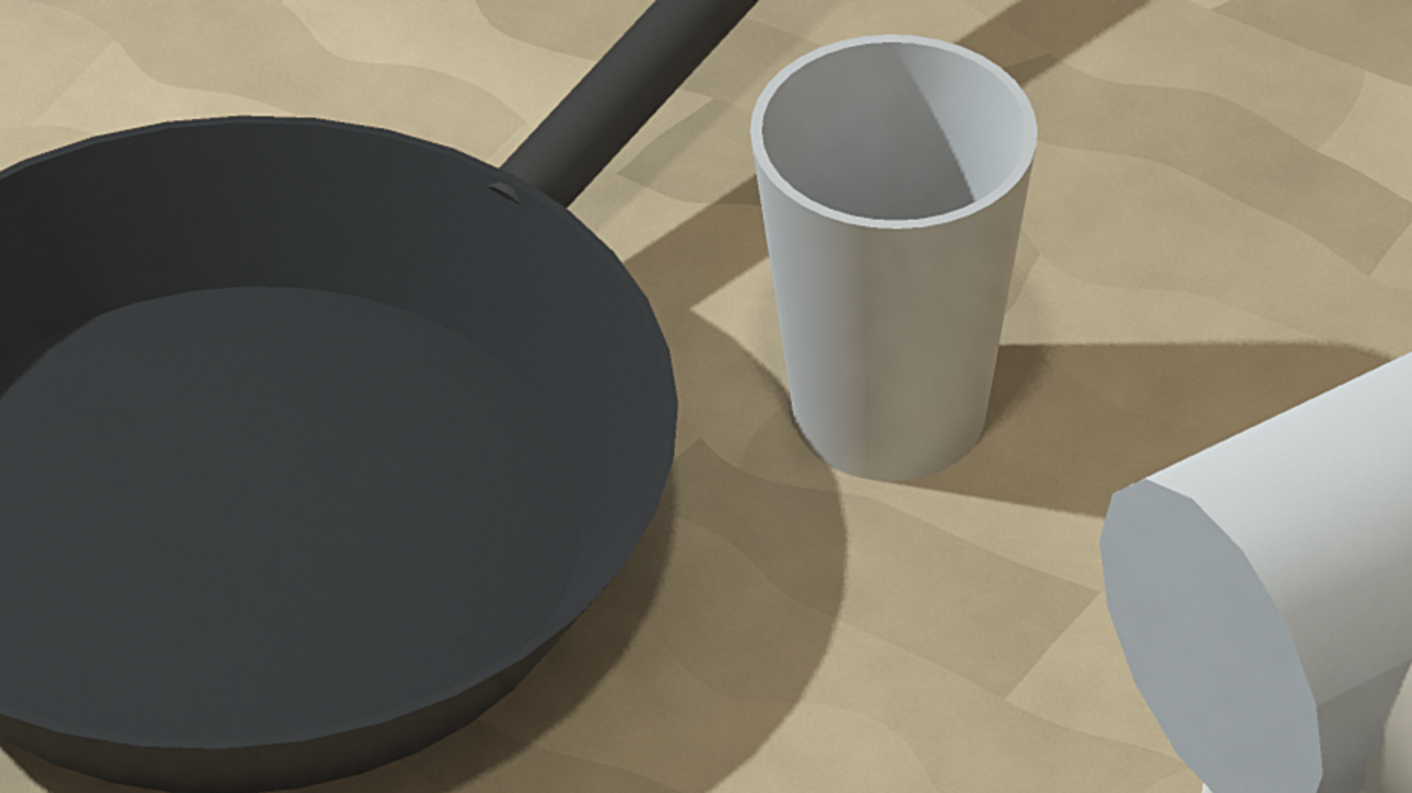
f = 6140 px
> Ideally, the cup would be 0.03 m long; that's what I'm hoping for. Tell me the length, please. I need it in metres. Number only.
0.12
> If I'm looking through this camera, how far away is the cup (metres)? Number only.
1.63
